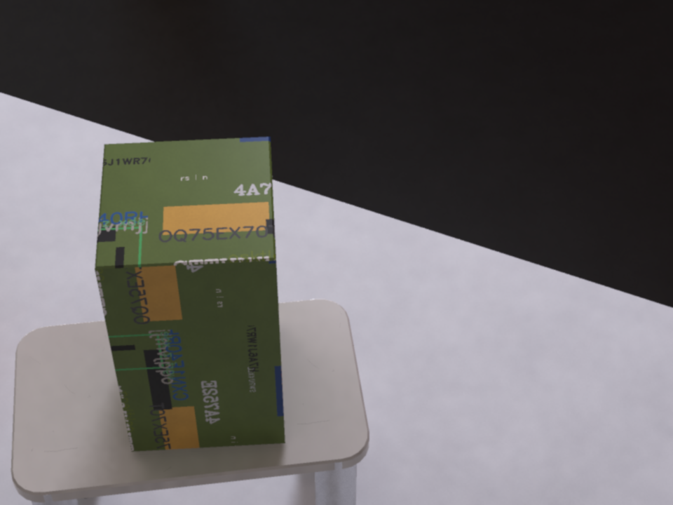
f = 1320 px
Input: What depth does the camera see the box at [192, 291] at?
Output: The camera is 523 mm from the box at [192, 291].
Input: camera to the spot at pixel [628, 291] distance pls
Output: Maybe 1895 mm.
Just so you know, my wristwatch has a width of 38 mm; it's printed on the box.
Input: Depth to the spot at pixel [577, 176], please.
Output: It's 2053 mm away.
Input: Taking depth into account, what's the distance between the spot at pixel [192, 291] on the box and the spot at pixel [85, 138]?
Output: About 438 mm, straight-line.
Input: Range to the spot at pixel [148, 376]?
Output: Looks like 562 mm.
